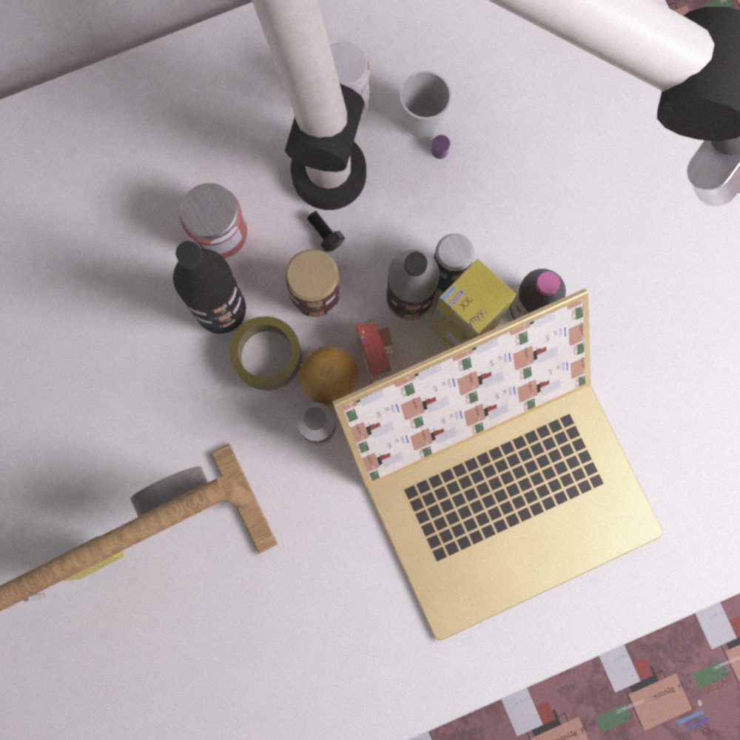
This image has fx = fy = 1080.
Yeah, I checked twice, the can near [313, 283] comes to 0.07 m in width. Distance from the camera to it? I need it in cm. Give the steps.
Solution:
Actual size: about 7.0 cm, as given
Edges: (286, 285), (338, 280)
Size in pixels = sqrt((338 - 286)^2 + (285 - 280)^2) = 52 px
Distance from the camera = focal length * actual size / size in pixels = 1080 * 7.0 / 52 = 145.4 cm
